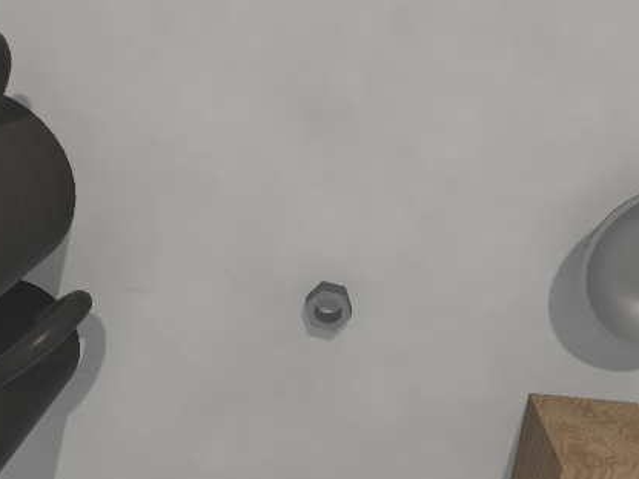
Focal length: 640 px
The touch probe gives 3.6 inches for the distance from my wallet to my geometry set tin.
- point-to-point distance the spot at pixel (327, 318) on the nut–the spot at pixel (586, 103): 5.9 inches
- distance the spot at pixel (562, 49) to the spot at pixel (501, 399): 6.7 inches
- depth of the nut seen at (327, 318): 11.9 inches
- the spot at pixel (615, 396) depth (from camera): 12.4 inches
